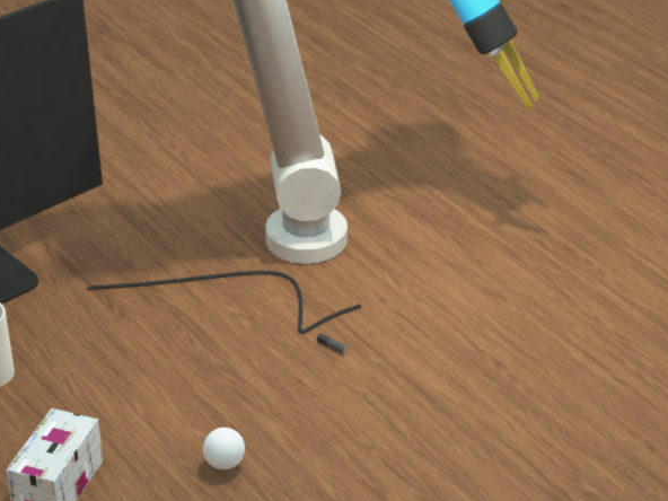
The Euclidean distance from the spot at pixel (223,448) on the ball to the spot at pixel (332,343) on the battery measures 0.3 meters.
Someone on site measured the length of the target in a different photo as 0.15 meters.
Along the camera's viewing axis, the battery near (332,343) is 2.5 meters out.
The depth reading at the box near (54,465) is 2.2 meters.
